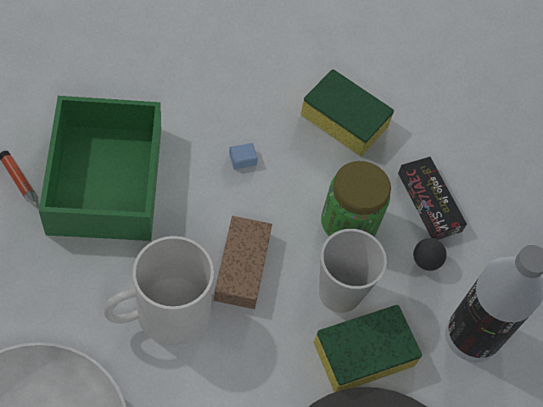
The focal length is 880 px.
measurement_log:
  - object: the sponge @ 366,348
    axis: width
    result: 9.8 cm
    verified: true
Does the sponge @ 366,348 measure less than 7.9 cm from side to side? no
